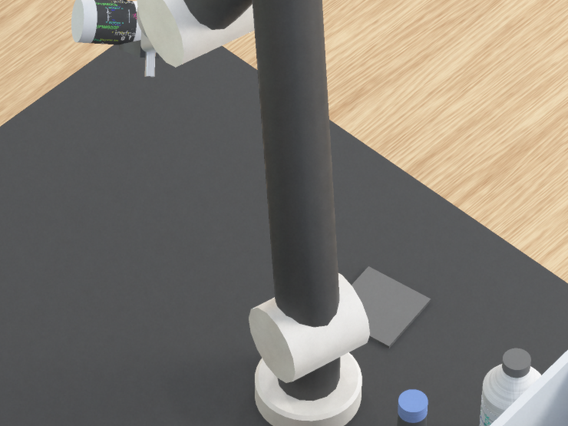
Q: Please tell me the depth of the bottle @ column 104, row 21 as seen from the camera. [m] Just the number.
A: 3.75
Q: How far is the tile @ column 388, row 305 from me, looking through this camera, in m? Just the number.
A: 3.87
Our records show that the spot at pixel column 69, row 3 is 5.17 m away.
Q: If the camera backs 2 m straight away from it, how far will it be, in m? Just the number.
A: 7.17
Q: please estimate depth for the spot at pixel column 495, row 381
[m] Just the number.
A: 3.69
